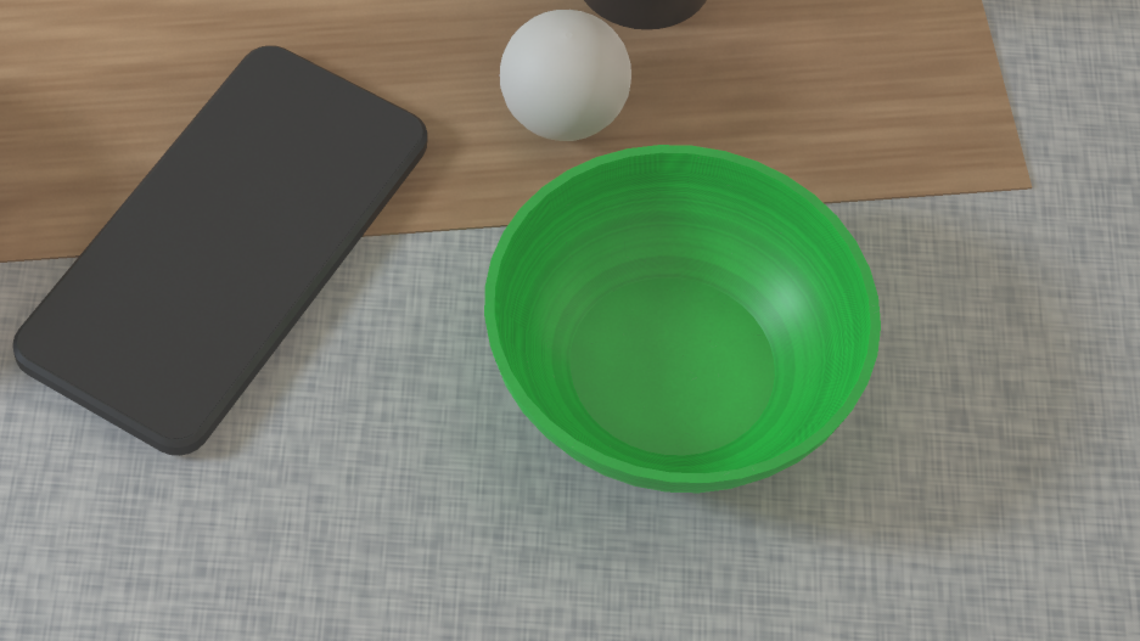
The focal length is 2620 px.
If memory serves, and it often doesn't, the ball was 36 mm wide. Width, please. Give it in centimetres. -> ~4.1 cm
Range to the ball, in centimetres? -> ~81 cm
